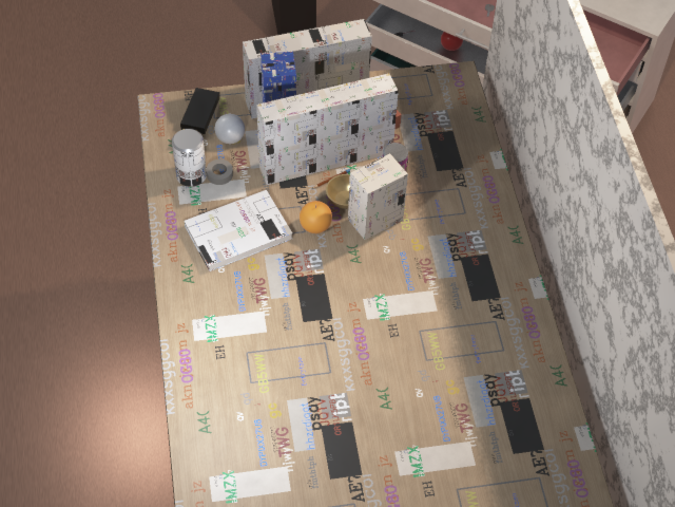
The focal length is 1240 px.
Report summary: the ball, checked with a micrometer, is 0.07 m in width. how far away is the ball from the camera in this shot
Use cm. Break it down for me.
True size ~ 7.0 cm (from the question)
Endpoints: (215, 128), (244, 128)
Size in the image = 244 - 215 = 29 px
Depth = focal length * true size / size in the image = 1240 * 7.0 / 29 = 299.3 cm
